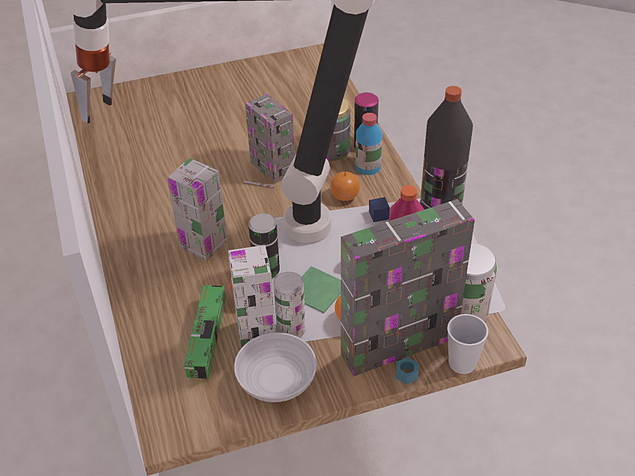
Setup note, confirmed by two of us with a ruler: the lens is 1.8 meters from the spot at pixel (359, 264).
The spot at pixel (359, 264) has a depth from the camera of 1.8 meters.
